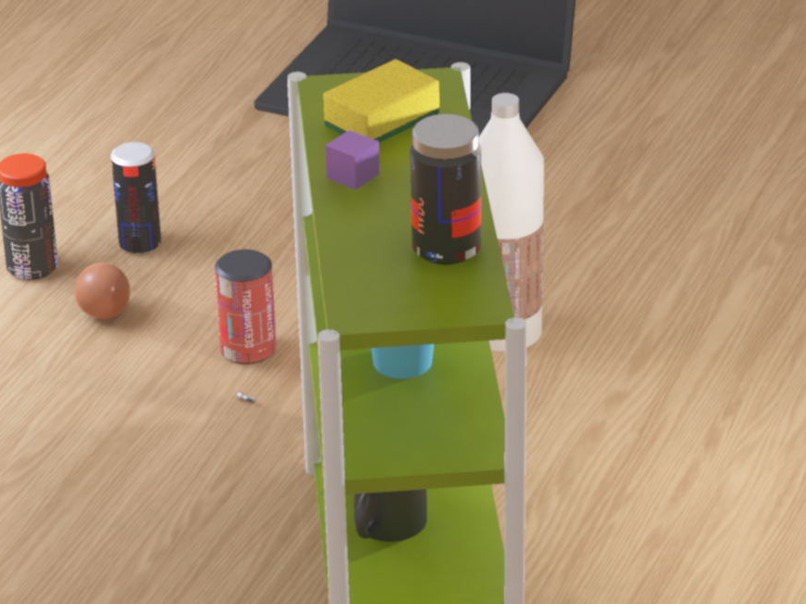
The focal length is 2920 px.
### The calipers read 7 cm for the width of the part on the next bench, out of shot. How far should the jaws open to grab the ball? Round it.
7 cm.

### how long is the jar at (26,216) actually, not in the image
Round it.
16 cm.

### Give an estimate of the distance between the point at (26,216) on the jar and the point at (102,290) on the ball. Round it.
15 cm.

